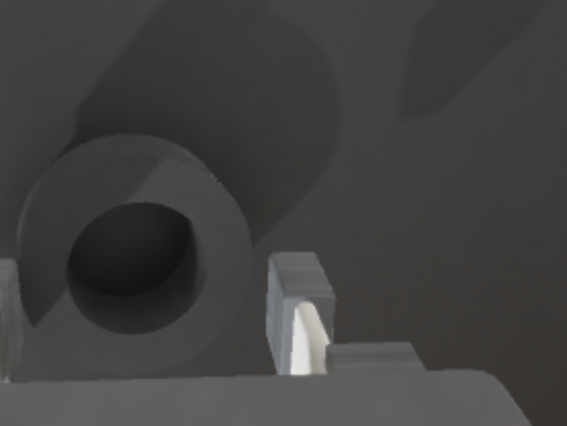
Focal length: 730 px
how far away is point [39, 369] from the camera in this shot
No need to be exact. 18 cm
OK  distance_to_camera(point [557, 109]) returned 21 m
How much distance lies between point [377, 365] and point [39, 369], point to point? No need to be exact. 10 cm
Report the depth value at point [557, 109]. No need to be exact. Roughly 21 cm. The 21 m figure must have the wrong number or unit.
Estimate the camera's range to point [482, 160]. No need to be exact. 21 cm
